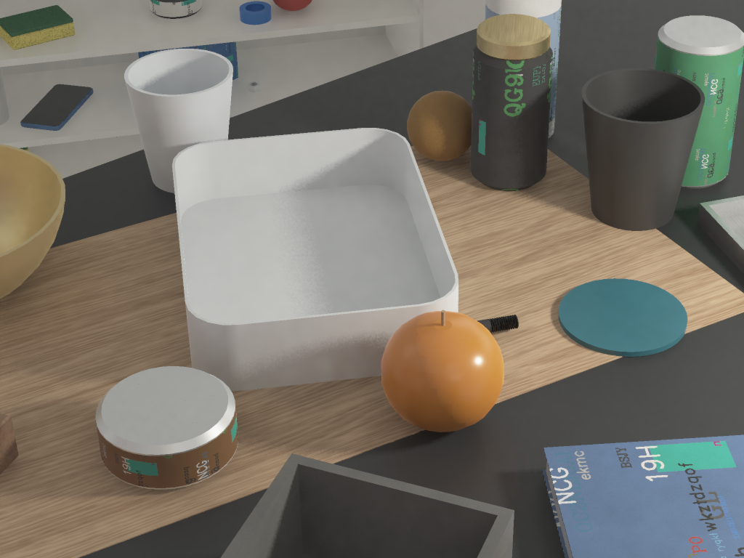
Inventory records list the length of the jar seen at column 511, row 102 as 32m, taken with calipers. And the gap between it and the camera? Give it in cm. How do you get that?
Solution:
32m can't be right, so I'll go by the picture.
Physical span ≈ 13.6 cm
Edges: (508, 190), (514, 14)
Span in the image = sqrt((514 - 508)^2 + (190 - 14)^2) = 176 px
Focal length ≈ 1510 px
Distance from the camera = focal length * physical span / span in the image = 1510 * 13.6 / 176 = 116.7 cm
